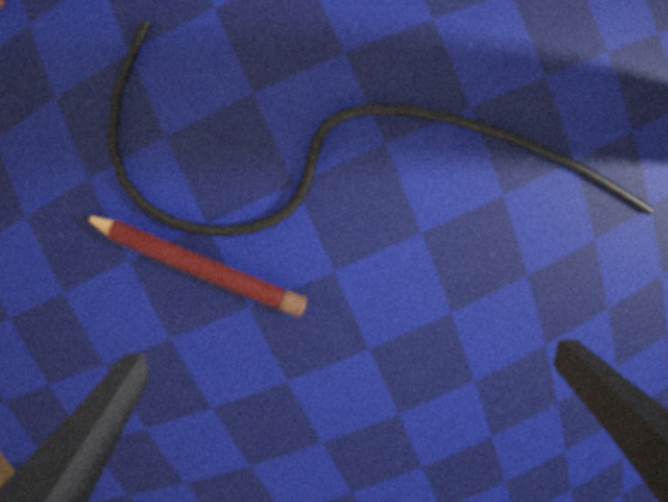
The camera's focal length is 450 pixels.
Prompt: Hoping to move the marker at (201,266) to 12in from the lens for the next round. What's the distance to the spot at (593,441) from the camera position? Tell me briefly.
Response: Approximately 11.8in.

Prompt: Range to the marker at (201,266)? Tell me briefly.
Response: Its depth is about 9.2in.

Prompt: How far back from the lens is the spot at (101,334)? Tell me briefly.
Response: The camera is 9.9in from the spot at (101,334).

